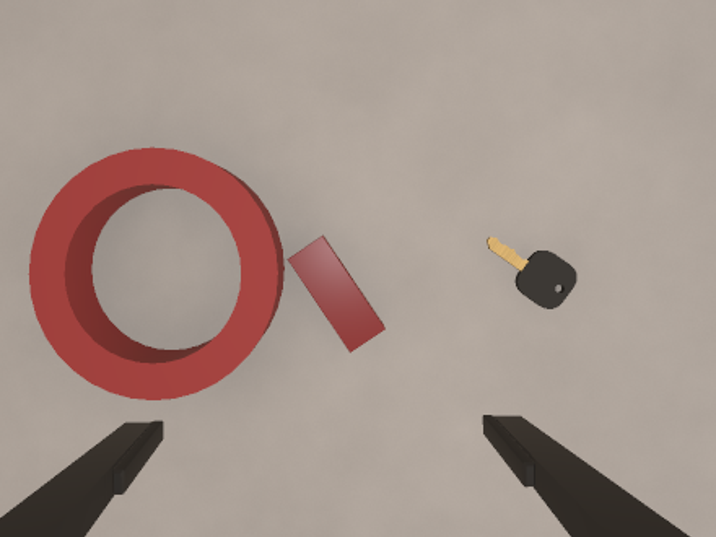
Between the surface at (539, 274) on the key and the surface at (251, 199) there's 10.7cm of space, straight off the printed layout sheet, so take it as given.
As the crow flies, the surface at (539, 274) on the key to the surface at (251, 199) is 10.7cm.
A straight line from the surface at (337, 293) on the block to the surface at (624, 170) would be 11.4cm long.
